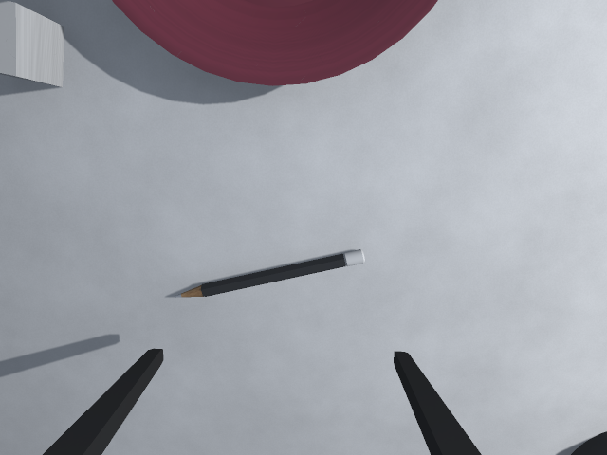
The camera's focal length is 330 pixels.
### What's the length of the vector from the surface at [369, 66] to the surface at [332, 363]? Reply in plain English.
I get 7.3 in.

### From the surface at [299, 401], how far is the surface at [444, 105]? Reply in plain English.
My estimate is 8.3 in.

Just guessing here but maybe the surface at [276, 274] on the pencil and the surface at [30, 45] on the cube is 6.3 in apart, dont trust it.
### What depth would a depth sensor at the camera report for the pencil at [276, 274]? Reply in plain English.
I'd say 7.9 in.

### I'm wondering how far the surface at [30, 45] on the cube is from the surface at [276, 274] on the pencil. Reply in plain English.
Straight line: 6.5 in.

